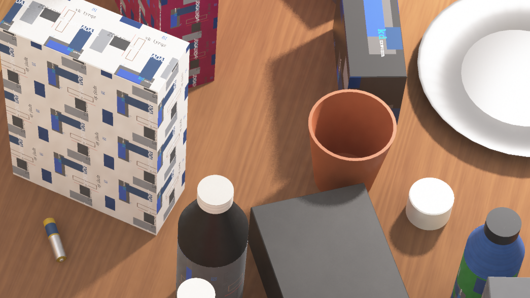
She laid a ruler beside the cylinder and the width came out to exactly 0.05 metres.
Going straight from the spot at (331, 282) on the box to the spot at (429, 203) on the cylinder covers 0.18 metres.
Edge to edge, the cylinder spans 0.05 metres.
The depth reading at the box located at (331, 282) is 1.88 metres.
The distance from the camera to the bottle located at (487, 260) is 1.84 metres.
